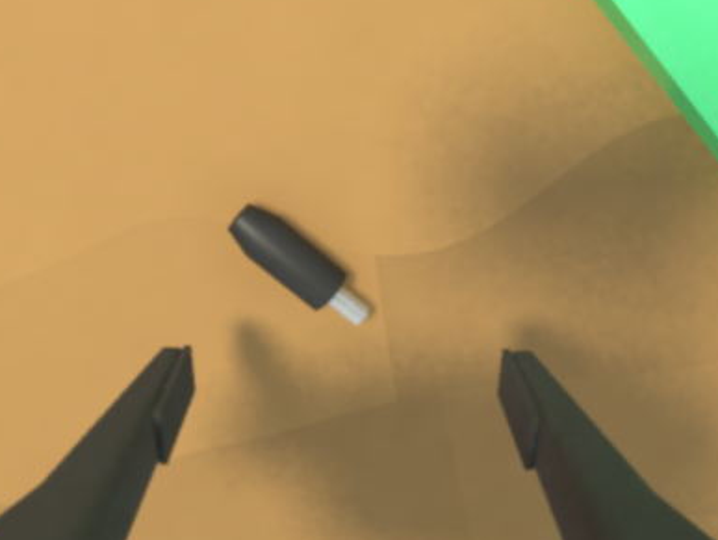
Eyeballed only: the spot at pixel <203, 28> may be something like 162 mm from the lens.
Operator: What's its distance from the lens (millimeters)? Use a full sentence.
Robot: The distance between the lens and the spot at pixel <203, 28> is 143 mm.
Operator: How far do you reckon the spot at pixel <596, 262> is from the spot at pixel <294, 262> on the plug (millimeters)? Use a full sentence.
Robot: A string stretched from the spot at pixel <294, 262> on the plug to the spot at pixel <596, 262> would measure 75 mm.
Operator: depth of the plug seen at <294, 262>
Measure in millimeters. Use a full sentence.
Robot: In camera coordinates, the plug seen at <294, 262> has a depth of 151 mm.
